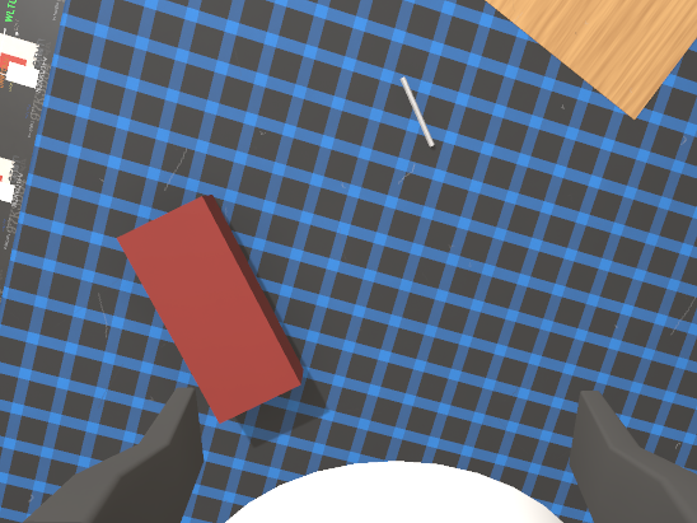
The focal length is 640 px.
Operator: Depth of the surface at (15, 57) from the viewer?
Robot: I'd estimate 110 cm.
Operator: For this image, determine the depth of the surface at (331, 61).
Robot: Looks like 38.8 cm.
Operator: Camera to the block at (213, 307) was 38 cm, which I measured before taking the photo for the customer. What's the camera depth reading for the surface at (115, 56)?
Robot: That's 39 cm.
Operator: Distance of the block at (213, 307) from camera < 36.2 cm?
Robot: no
